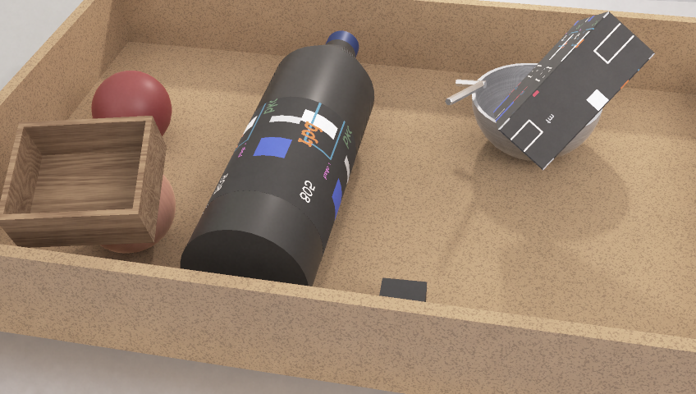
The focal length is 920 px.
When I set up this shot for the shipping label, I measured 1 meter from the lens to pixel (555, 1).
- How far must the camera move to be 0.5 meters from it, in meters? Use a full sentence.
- It works out to 0.5 meters.
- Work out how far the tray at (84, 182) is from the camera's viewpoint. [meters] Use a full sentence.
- The tray at (84, 182) sits 0.65 meters from the camera.
